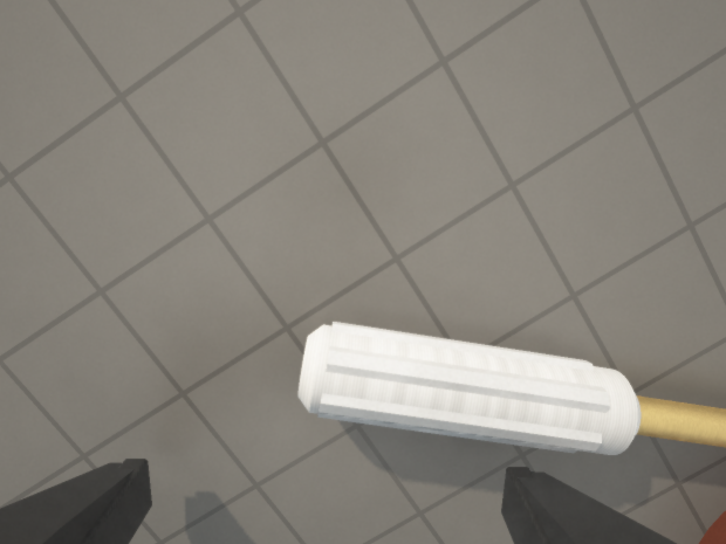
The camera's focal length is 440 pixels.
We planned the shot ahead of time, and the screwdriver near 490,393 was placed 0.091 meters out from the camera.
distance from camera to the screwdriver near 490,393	0.091 meters
